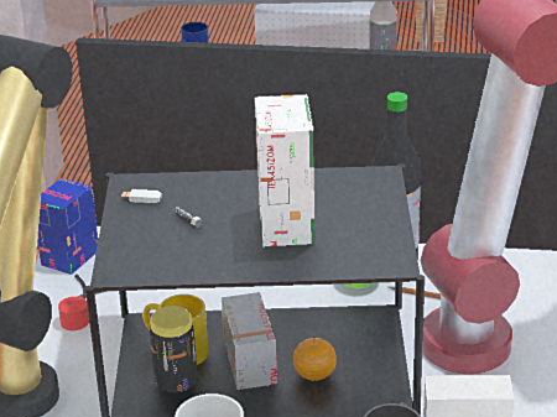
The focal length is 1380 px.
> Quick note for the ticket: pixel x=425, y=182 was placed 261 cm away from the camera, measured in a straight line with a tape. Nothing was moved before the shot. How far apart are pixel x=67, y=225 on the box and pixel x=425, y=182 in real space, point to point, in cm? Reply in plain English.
I get 71 cm.
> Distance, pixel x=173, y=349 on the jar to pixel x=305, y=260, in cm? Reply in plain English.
26 cm
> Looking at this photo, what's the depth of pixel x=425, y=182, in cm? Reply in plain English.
The depth is 261 cm.
